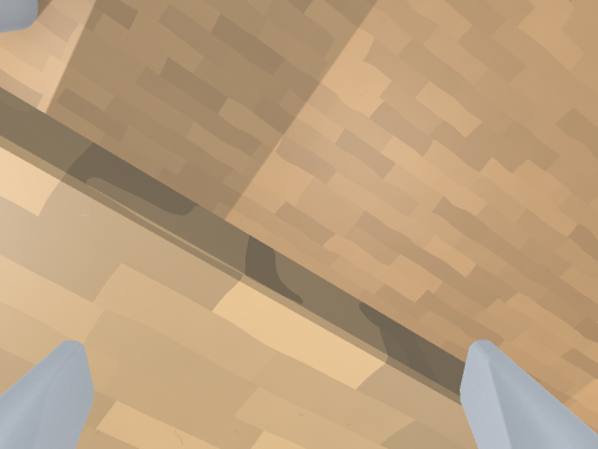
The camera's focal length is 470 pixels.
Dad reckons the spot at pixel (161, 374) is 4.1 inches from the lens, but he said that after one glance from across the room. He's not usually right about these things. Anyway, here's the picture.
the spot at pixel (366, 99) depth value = 33.5 inches
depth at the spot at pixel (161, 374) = 6.4 inches
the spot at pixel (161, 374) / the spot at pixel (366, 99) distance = 30 inches
